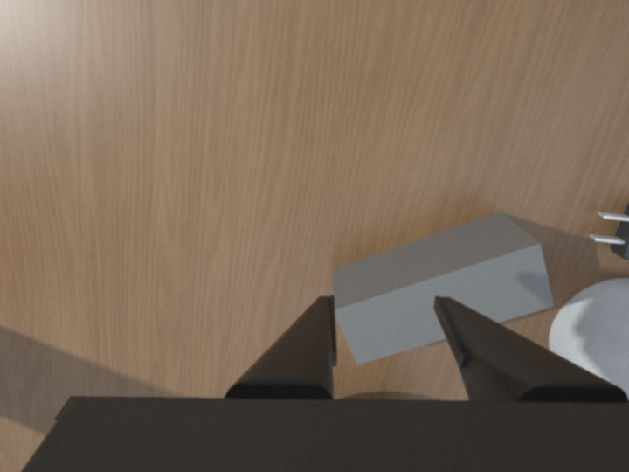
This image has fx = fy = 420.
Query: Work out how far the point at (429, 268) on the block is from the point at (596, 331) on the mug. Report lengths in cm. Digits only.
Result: 10
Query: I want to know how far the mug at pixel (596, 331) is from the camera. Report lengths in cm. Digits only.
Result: 21.9
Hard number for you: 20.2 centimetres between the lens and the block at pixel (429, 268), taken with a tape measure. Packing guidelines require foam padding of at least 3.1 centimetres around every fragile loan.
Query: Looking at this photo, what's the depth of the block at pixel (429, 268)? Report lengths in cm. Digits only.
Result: 20.2
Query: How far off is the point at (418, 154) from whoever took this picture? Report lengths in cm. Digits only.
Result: 21.7
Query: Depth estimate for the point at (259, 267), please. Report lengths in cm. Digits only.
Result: 24.4
